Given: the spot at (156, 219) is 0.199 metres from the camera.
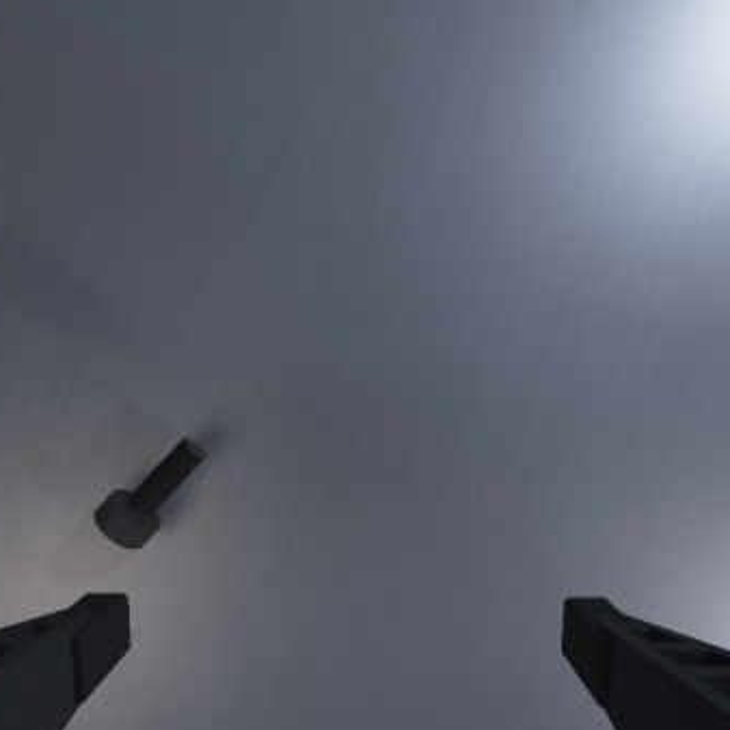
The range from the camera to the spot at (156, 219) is 0.199 metres.
